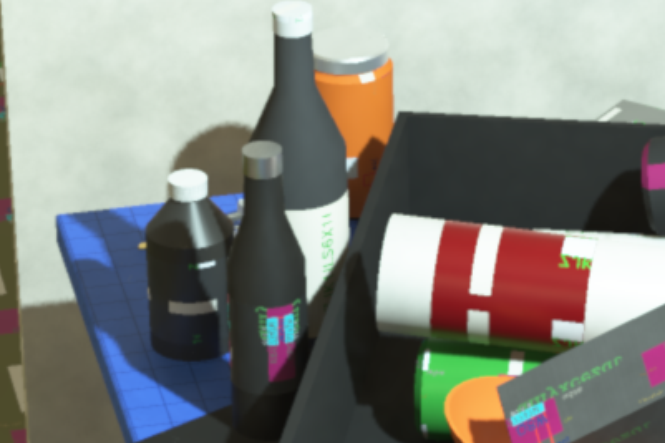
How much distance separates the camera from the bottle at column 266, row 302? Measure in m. 3.56
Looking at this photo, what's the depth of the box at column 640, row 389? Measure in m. 3.35
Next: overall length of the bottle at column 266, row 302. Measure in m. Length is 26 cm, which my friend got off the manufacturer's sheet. 0.26
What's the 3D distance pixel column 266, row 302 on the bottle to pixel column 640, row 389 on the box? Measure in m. 0.38
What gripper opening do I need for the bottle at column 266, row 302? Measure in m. 0.06
